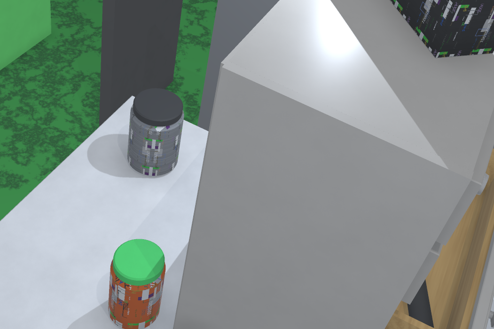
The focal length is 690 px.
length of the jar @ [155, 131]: 141 mm
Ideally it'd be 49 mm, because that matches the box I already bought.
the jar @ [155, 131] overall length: 141 mm
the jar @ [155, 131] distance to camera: 1036 mm
